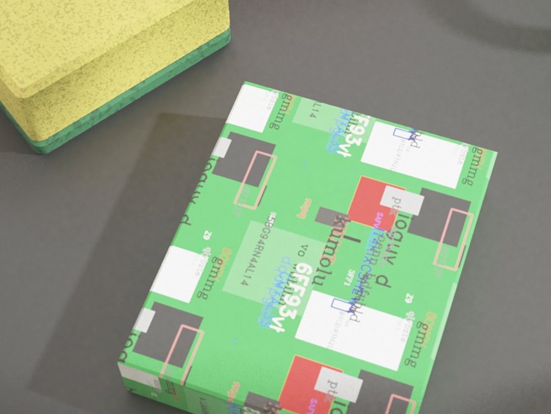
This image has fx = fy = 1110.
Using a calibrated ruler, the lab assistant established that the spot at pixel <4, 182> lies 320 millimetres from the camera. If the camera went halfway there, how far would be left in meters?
0.16 meters

